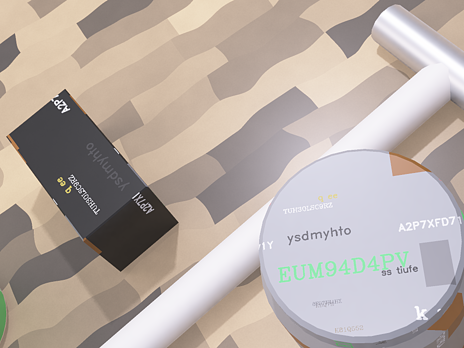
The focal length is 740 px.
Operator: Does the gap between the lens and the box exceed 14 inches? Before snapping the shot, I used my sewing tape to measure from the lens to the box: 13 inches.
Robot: nope
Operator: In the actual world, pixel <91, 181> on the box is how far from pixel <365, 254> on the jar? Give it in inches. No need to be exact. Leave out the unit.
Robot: 6
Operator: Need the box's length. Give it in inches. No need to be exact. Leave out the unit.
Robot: 3
